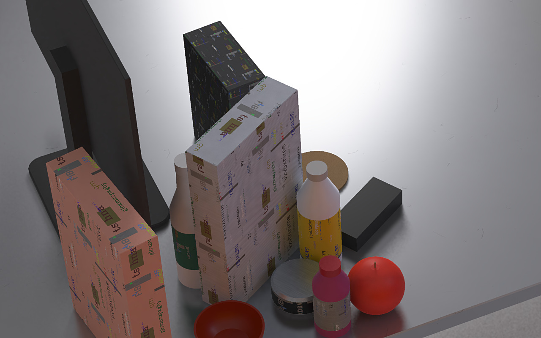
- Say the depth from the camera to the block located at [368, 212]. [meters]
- 2.77 m
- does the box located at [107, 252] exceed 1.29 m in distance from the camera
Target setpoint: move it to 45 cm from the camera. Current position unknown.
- yes
